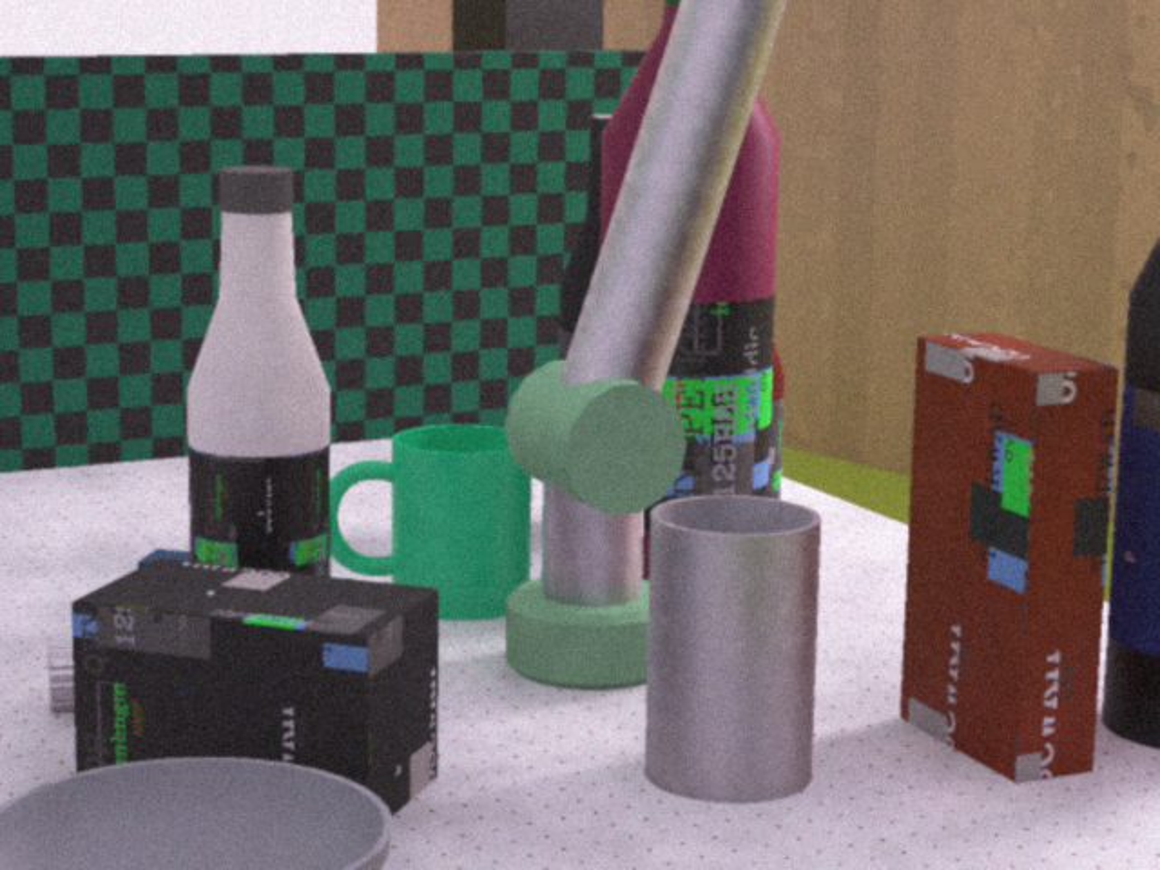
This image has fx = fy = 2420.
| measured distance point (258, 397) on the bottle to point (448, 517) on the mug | 19.2 cm |
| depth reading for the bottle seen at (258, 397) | 100.1 cm |
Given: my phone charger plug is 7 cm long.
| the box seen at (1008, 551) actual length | 17.5 cm |
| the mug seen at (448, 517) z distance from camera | 117.1 cm |
